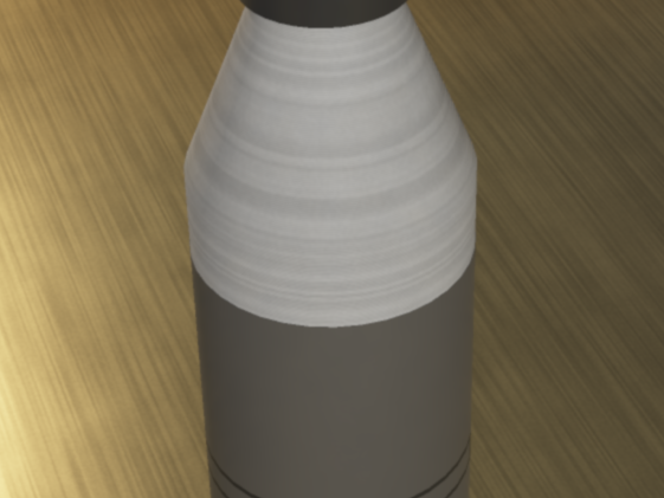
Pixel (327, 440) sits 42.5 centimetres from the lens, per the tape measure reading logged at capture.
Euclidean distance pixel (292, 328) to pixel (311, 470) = 3.9 centimetres
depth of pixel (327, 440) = 42.5 centimetres
